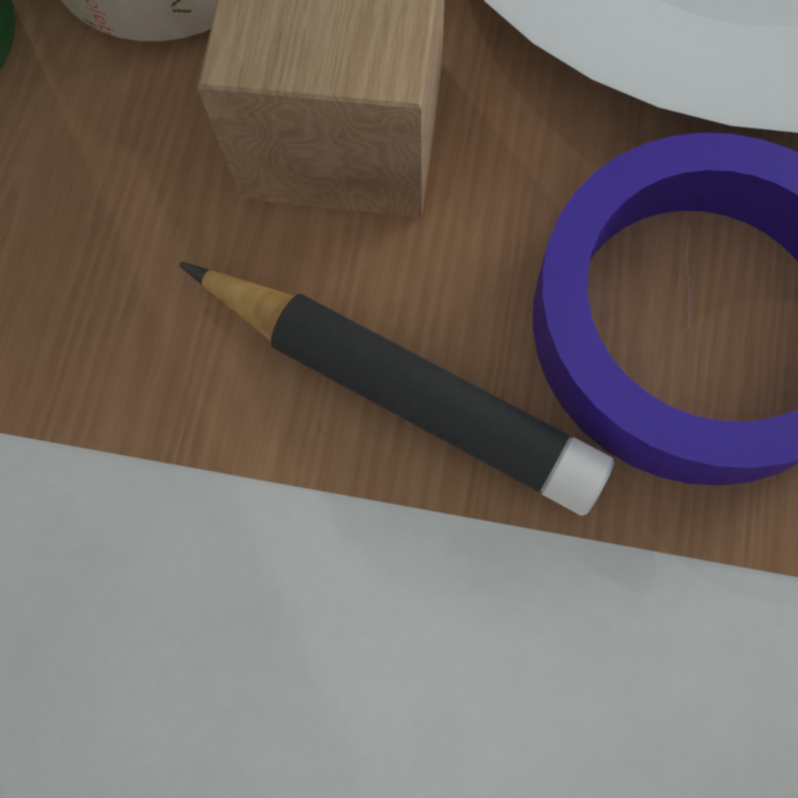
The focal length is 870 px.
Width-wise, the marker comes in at 1.8 cm.
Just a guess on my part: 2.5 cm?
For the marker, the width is 1.8 cm.
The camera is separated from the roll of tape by 23.9 cm.
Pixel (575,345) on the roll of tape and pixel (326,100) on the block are 9.3 cm apart.
